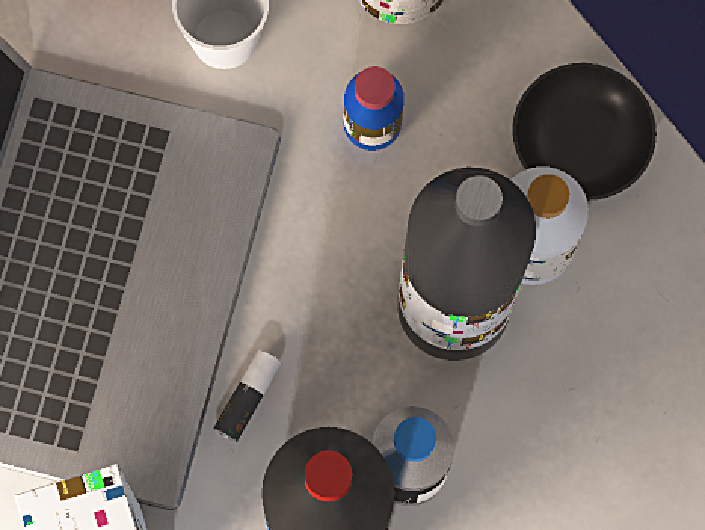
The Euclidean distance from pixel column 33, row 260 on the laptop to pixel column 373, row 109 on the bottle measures 0.3m.
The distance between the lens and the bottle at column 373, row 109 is 1.8m.
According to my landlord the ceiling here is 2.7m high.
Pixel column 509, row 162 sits 1.9m from the camera.
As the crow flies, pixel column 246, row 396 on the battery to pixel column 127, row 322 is 0.1m.
